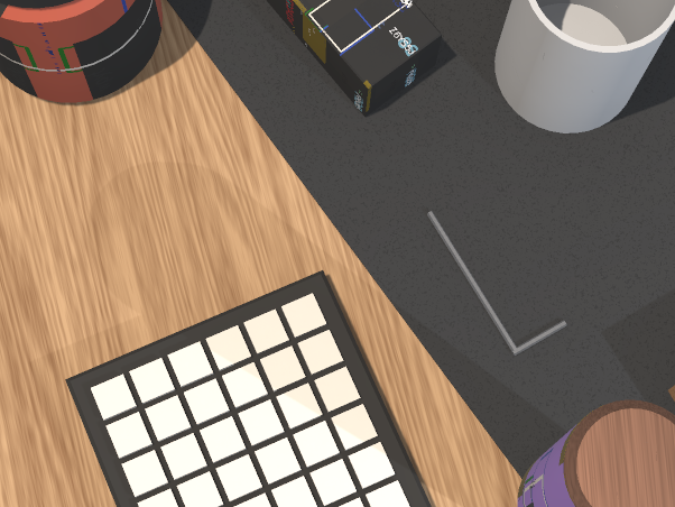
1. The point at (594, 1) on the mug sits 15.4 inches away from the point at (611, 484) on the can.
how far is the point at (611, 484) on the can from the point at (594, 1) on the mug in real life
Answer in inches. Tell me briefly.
Based on your figure, 15.4 inches.
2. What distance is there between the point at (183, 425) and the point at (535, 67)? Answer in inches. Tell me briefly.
Straight line: 12.5 inches.
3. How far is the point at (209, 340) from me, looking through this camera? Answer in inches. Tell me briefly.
37.3 inches from the camera.
